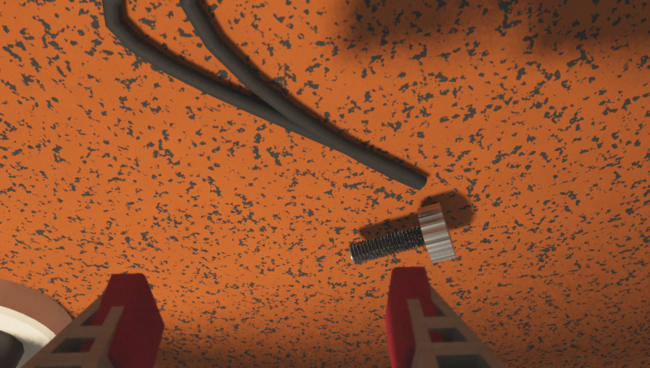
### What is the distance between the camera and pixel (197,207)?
approx. 24.1 centimetres

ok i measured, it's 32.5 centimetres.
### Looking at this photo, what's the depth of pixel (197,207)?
32.5 centimetres

